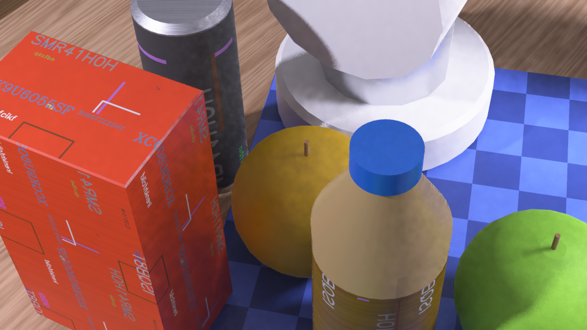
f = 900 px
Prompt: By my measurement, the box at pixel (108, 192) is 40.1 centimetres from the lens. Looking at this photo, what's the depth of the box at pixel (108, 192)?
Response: 40.1 centimetres

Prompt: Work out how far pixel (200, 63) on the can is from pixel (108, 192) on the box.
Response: 14.5 centimetres

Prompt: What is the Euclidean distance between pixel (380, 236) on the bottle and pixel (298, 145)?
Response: 12.8 centimetres

